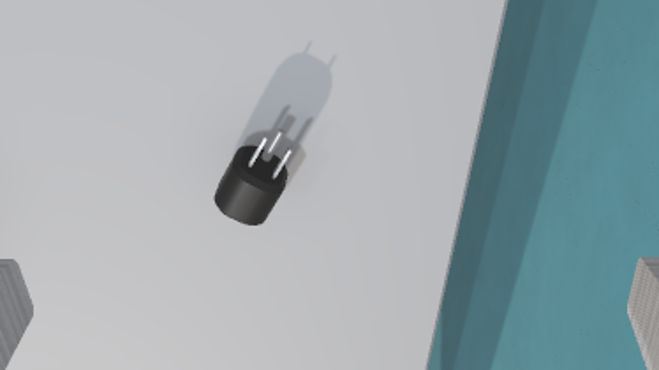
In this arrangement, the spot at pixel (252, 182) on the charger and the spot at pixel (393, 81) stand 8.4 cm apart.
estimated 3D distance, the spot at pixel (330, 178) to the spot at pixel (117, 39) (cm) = 12.3
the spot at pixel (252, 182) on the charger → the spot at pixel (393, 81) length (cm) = 8.4
